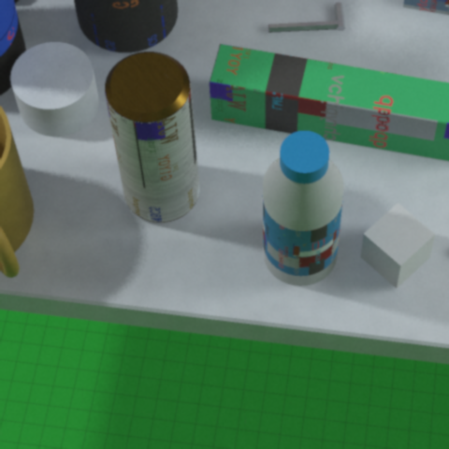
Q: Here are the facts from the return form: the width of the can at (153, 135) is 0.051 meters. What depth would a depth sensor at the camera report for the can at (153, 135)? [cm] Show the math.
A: Physical size: about 5.1 cm (as stated)
Opposite edges: (114, 143), (193, 130)
Size in the image = sqrt((193 - 114)^2 + (143 - 130)^2) = 80 px
Focal length: about 1350 px
Distance = focal length * physical size / size in the image = 1350 * 5.1 / 80 = 86.1 cm
